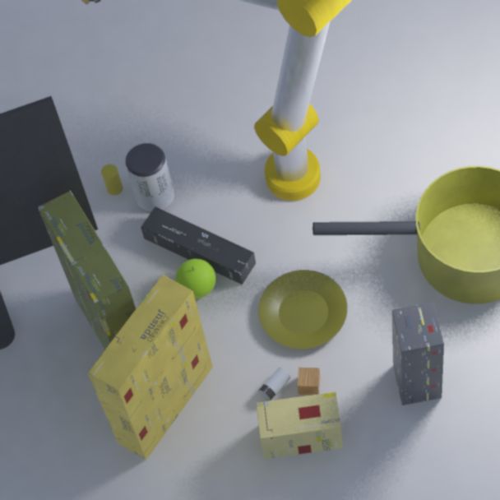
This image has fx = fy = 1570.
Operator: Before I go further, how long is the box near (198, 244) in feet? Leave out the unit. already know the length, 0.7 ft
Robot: 0.7
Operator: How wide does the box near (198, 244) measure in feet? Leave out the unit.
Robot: 0.2
